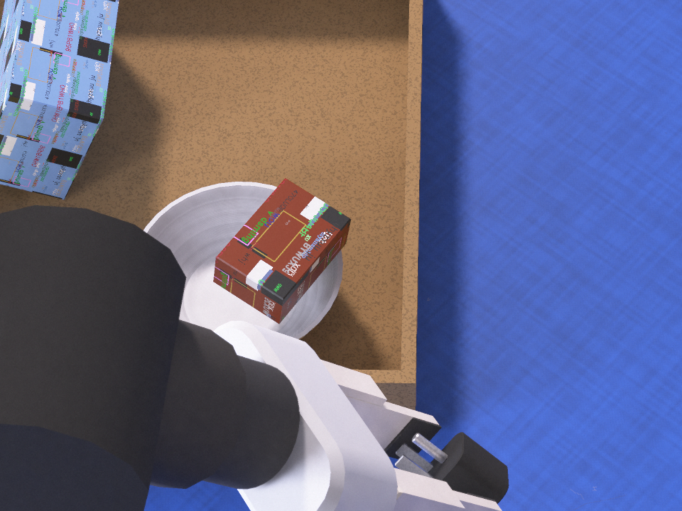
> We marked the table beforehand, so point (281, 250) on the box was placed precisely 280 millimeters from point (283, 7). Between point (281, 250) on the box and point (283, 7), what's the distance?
Straight line: 280 millimeters.
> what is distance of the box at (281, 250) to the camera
That's 1287 millimeters.
